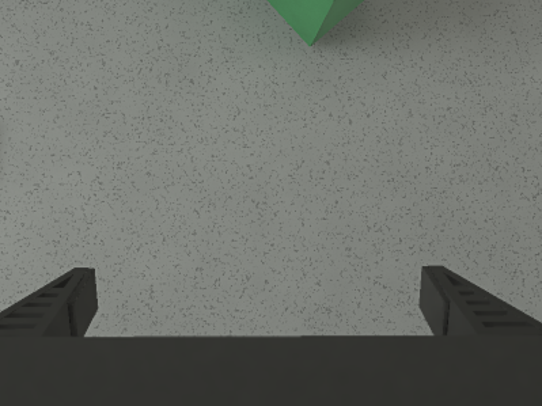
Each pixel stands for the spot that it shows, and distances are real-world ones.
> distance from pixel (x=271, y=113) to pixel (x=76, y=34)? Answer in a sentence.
I'd say 4.9 in.
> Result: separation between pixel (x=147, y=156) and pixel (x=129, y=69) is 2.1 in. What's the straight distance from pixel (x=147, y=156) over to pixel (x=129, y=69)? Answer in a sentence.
That's given as 2.1 in.
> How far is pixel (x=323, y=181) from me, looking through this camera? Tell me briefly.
13.4 in.
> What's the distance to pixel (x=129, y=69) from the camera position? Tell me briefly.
13.1 in from the camera.
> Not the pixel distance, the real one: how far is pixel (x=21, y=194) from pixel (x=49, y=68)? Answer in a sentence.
I get 3 in.
